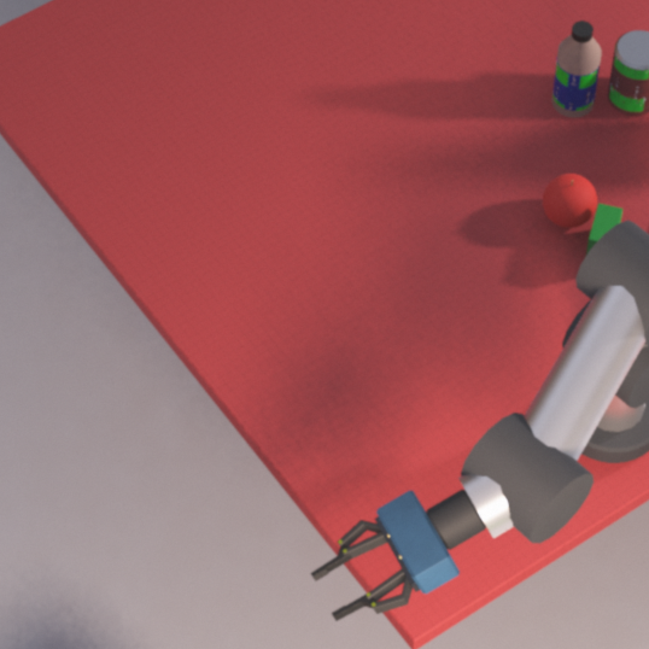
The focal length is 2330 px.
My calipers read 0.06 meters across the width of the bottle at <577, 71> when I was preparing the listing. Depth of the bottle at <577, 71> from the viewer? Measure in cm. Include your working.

Actual size ≈ 6.0 cm (your figure)
Opposite edges: (556, 66), (597, 71)
Size in pixels = √((597 − 556)² + (71 − 66)²) = 41 px
Distance from the camera = focal length × actual size ÷ size in pixels = 2330 × 6.0 ÷ 41 = 341.0 cm
